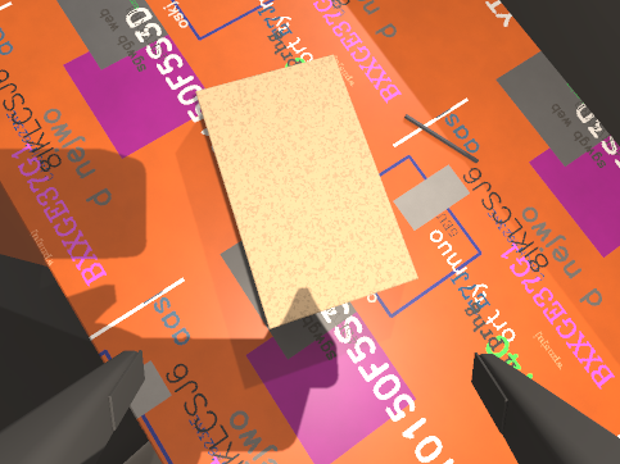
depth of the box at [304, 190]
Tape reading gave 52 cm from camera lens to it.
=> 52 cm
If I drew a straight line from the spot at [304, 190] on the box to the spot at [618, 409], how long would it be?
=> 45 cm
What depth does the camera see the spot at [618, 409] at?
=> 55 cm
